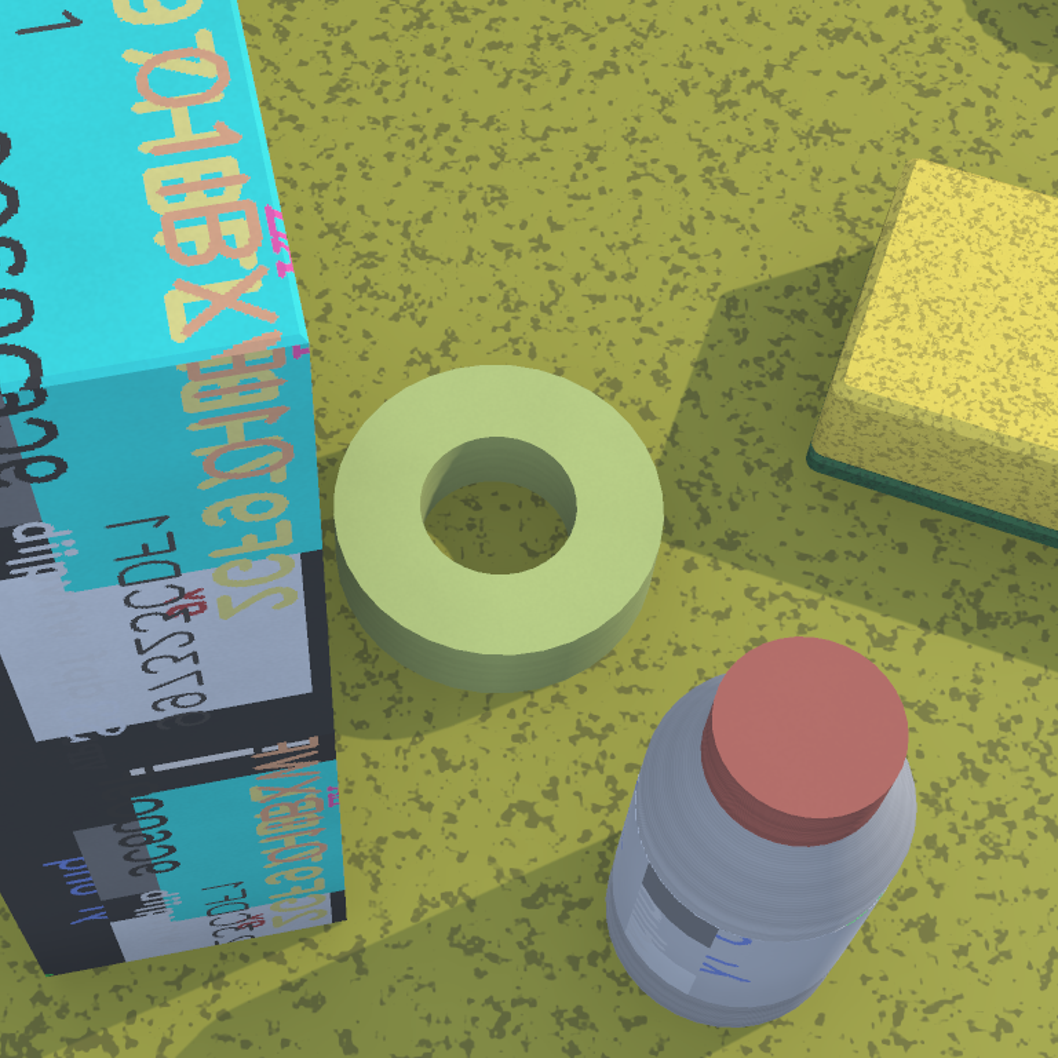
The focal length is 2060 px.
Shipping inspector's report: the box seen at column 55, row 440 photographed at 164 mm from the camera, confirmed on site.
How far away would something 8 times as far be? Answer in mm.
1312
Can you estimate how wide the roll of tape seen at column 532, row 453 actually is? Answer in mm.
48
